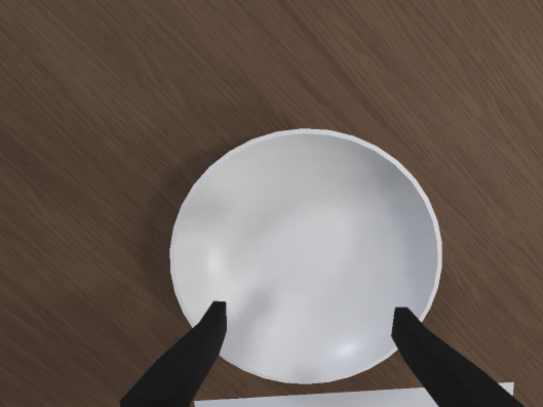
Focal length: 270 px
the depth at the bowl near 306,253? Approximately 8.6 inches.
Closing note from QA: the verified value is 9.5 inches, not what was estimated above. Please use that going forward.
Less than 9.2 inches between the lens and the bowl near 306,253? No.
